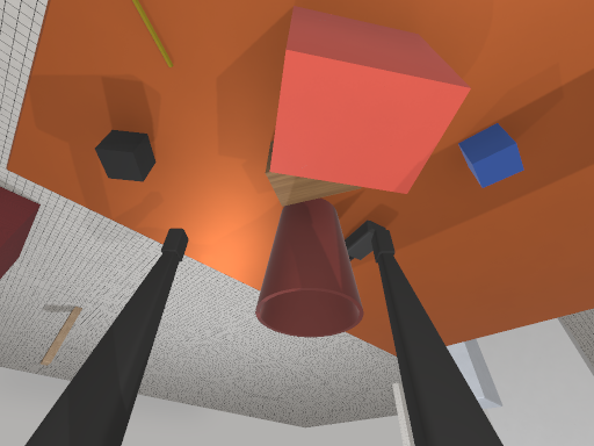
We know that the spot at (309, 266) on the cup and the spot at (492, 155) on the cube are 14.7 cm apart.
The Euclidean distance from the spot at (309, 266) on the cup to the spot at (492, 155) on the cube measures 14.7 cm.
